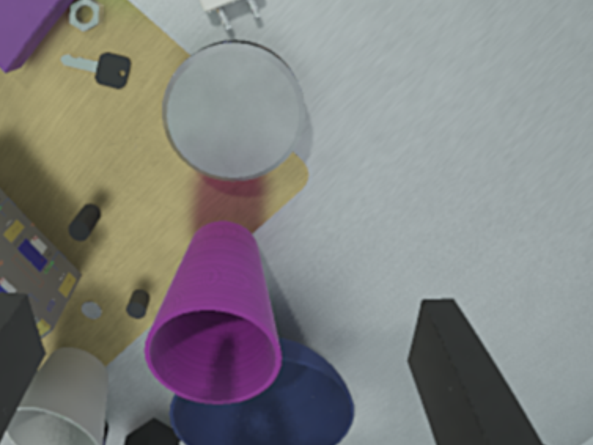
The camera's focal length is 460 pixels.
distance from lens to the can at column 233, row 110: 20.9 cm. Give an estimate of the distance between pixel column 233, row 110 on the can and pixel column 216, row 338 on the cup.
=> 12 cm.
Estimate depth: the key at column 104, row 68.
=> 21.7 cm.
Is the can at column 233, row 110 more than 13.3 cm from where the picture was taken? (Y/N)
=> Y.
